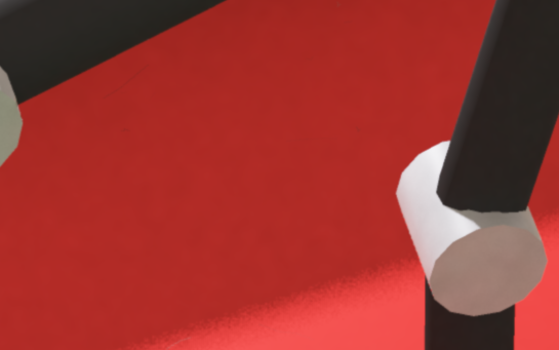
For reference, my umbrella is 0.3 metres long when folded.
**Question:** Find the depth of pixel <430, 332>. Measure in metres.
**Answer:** The camera is 2.53 metres from pixel <430, 332>.

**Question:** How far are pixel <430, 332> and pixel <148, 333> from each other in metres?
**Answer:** 0.25 metres or so.

